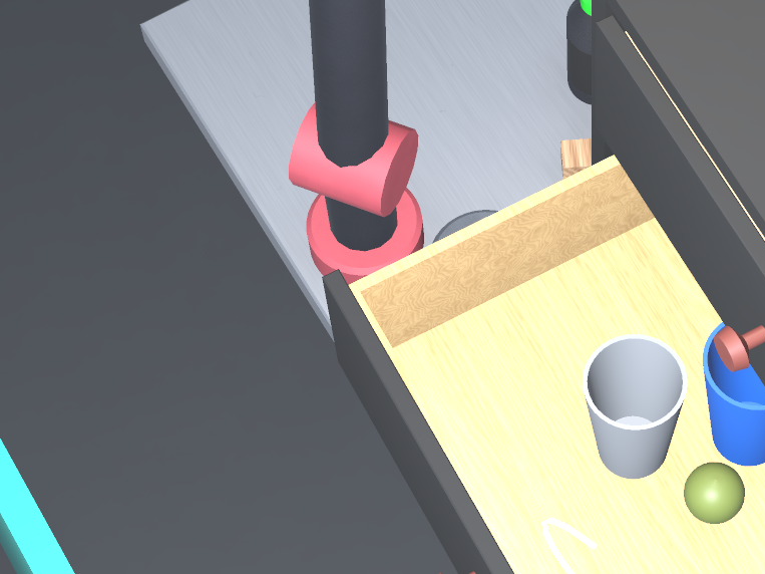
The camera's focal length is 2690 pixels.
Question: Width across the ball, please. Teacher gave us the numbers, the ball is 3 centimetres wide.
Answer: 3 centimetres

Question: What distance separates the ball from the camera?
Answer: 134 centimetres

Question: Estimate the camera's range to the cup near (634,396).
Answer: 137 centimetres

